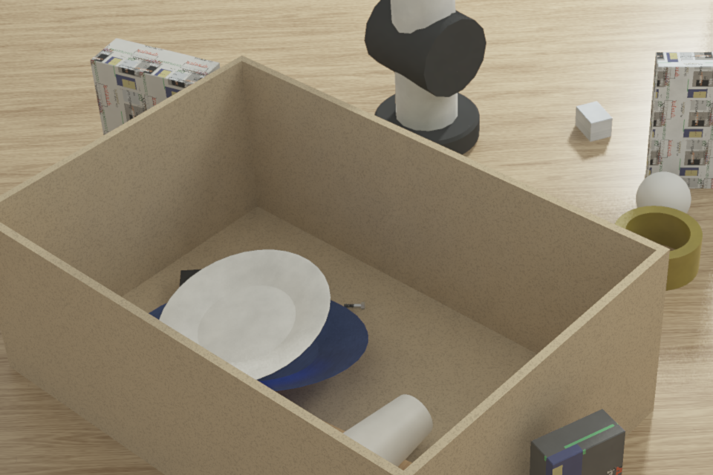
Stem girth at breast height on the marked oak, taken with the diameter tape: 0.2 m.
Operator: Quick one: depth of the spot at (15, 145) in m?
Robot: 2.09 m
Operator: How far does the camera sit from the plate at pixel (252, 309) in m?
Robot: 1.64 m
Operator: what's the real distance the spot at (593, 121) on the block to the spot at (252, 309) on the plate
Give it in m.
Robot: 0.61 m
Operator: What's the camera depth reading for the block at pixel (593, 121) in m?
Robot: 2.02 m
